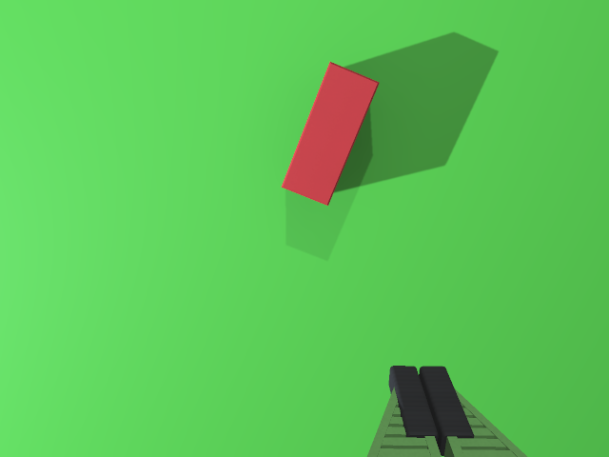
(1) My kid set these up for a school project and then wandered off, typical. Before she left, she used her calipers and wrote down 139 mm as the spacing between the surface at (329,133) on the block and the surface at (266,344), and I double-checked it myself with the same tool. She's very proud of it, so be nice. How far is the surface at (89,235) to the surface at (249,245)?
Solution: Around 95 mm
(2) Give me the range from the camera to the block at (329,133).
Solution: Around 207 mm
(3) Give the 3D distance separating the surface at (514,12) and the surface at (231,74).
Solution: Around 153 mm
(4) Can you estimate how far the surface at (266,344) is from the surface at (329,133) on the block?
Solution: 139 mm
